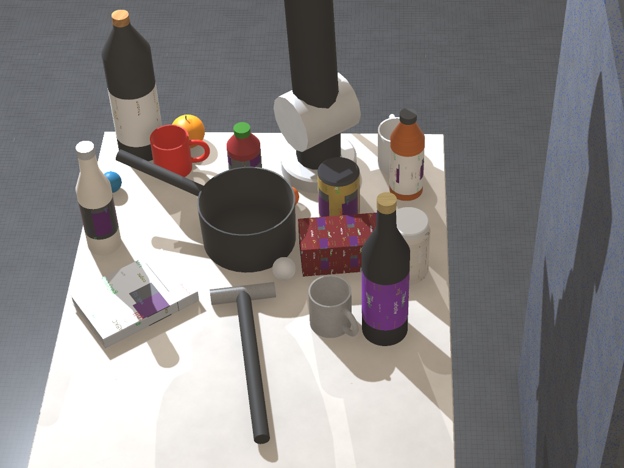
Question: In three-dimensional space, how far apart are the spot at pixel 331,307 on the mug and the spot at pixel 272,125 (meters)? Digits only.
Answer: 1.63

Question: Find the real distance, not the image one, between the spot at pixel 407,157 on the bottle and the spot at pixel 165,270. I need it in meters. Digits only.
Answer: 0.47

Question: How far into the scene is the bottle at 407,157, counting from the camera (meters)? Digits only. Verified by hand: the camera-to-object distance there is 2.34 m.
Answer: 2.34

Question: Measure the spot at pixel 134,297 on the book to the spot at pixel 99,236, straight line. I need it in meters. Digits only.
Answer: 0.14

